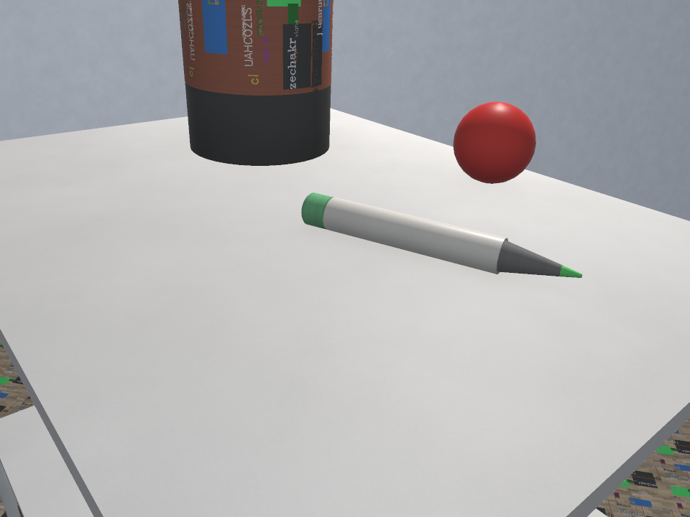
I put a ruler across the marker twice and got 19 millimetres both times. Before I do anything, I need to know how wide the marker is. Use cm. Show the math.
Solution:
Real size = 1.9 cm (your figure)
There's nothing to calculate: the width is 1.9 cm.
